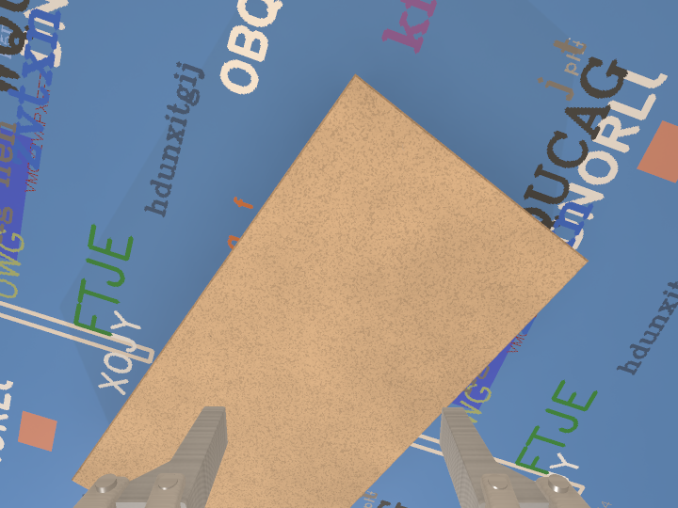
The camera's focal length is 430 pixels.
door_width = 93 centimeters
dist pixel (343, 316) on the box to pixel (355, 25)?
12.2 centimeters
